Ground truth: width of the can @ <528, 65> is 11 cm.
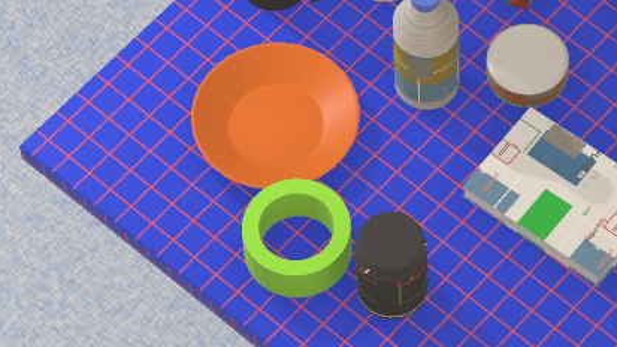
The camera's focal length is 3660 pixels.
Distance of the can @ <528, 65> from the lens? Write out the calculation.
Actual size ≈ 11.0 cm (as stated)
Edges: (487, 65), (568, 65)
Size in pixels = 568 - 487 = 81 px
Depth = focal length * actual size / size in pixels = 3660 * 11.0 / 81 = 497.0 cm
